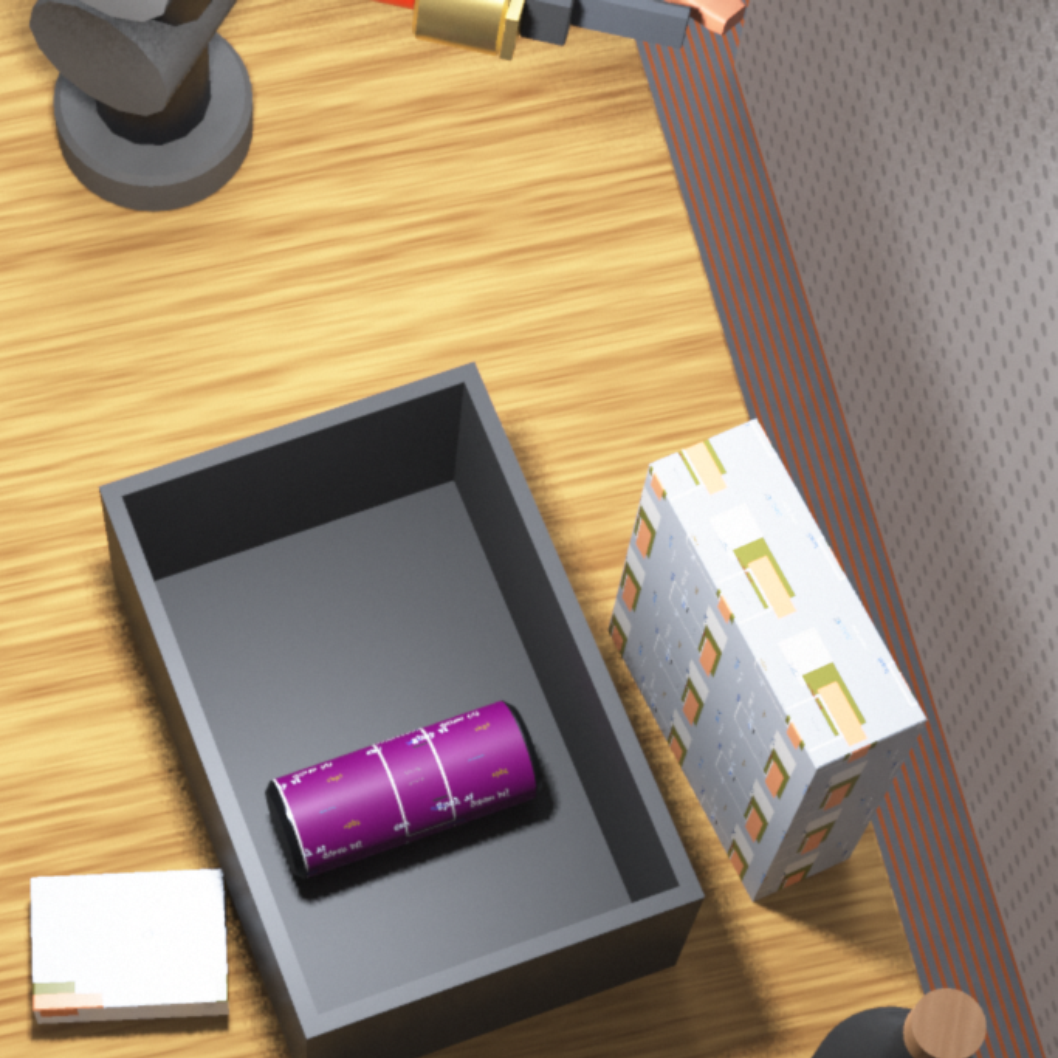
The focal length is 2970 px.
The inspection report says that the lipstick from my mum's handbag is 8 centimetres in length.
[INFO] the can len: 14 centimetres
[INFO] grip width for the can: 5 centimetres
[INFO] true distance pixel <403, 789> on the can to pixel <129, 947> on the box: 16 centimetres
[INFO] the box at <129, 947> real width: 10 centimetres
